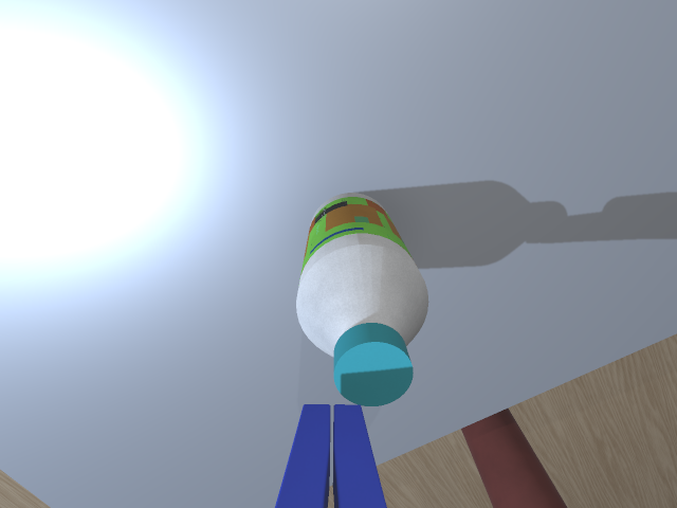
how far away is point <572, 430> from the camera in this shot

Looks like 1.45m.

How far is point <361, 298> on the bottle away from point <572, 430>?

approx 1.725m

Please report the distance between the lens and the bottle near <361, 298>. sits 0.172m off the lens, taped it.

0.172m.

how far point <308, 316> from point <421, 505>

It comes to 1.99m.

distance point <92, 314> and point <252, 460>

It comes to 0.239m.

